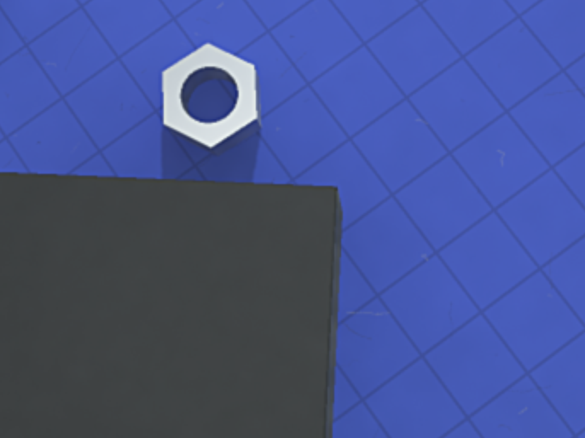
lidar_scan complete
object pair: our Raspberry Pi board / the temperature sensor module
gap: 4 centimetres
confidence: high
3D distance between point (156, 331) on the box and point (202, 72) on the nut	12 centimetres
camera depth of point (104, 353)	38 centimetres
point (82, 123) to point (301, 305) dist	15 centimetres
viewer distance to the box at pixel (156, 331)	38 centimetres
